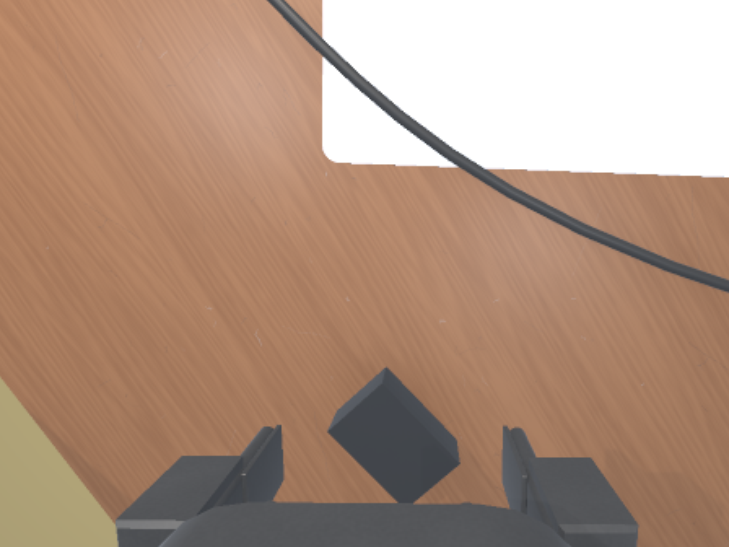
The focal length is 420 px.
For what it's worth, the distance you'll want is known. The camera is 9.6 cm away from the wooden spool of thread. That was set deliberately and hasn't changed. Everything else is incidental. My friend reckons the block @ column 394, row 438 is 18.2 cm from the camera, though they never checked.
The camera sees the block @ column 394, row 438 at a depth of 20.5 cm.
